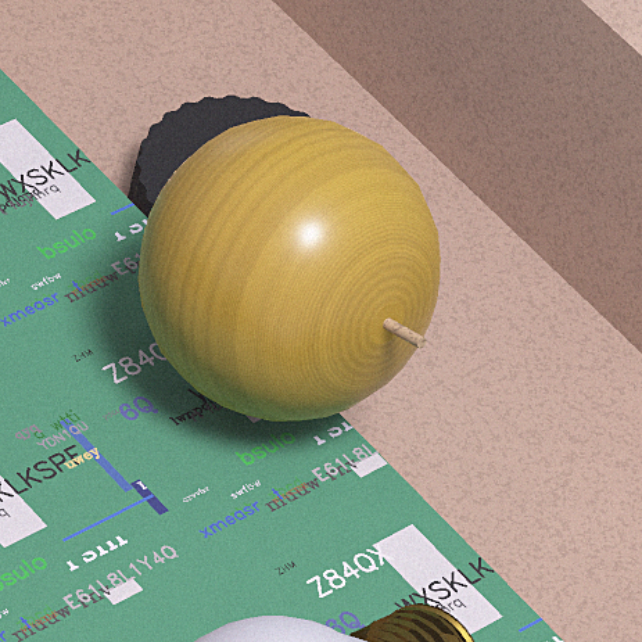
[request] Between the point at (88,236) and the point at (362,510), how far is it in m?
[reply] about 0.091 m
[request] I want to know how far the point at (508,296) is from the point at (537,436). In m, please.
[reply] about 0.043 m
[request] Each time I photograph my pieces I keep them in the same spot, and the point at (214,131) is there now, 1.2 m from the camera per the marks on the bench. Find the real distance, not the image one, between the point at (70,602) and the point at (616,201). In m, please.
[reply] about 0.19 m
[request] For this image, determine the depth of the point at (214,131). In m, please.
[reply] 1.2 m
